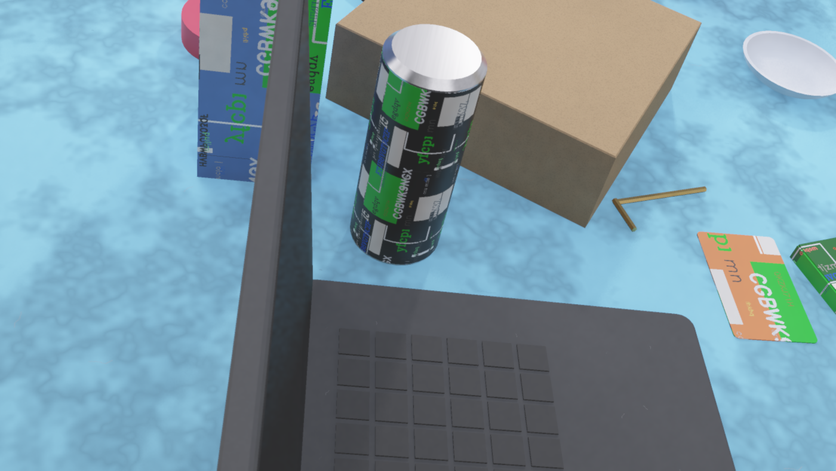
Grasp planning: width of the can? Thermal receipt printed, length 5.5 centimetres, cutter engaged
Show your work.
Distance ~ 49.6 cm
Edges: (366, 133), (462, 157)
Apparent span = sqrt((462 - 366)**2 + (157 - 133)**2) = 99 px
Focal length ~ 950 px
True span = distance * apparent span / focal length = 49.6 * 99 / 950 = 5.2 cm
